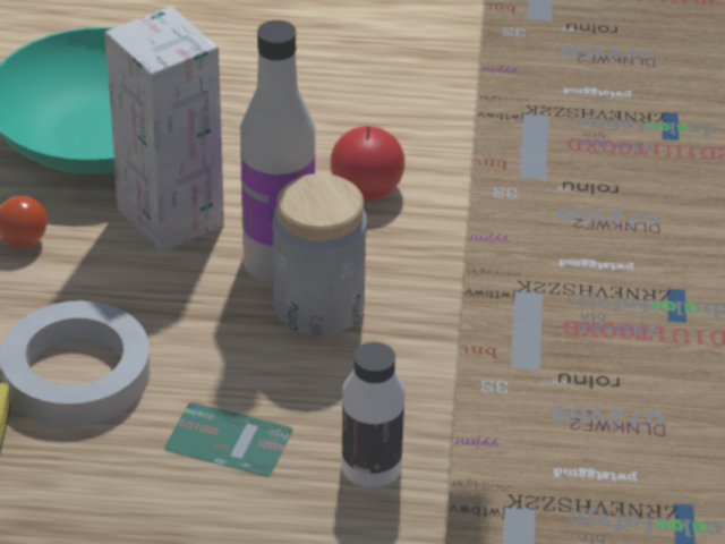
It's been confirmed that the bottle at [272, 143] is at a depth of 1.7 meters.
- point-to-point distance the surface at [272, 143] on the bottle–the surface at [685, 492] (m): 1.1
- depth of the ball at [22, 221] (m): 1.8
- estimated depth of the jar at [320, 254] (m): 1.7
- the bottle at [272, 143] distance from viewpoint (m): 1.7
